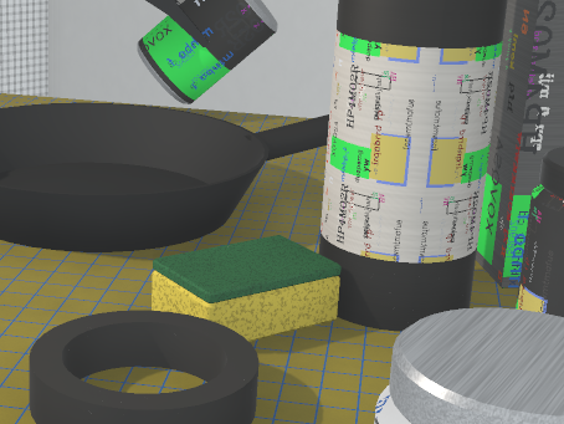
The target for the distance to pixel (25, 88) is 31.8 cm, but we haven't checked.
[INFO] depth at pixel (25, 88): 455.9 cm.
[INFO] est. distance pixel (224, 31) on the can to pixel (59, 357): 53.8 cm.
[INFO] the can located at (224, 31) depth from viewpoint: 101.4 cm.
